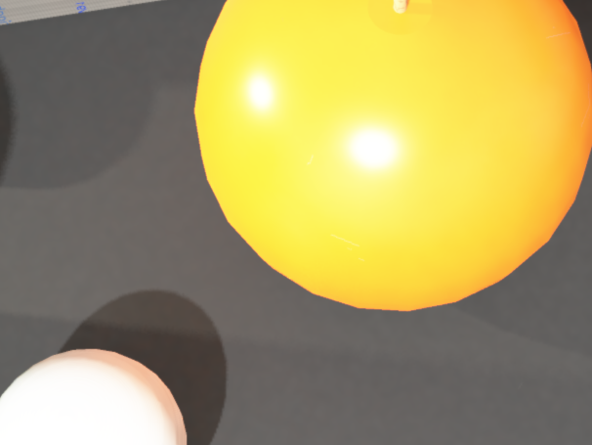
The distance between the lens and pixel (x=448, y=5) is 23 centimeters.
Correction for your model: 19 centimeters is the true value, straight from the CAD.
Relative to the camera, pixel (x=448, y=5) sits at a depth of 19 centimeters.
